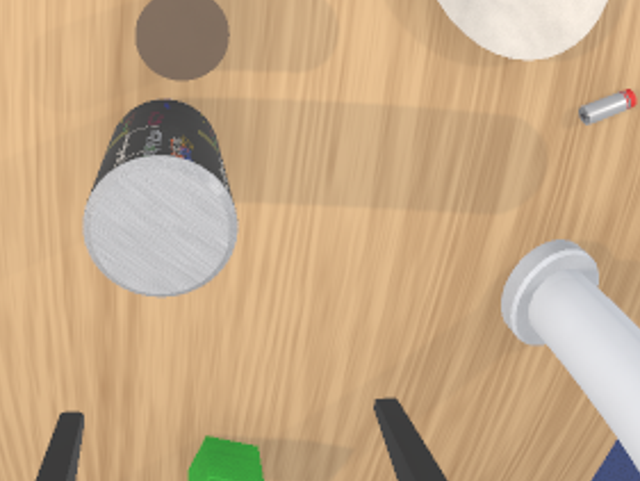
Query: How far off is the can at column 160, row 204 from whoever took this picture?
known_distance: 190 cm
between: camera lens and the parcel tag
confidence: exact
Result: 22.1 cm
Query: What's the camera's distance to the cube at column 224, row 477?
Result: 40.8 cm
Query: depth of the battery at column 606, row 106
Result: 37.9 cm
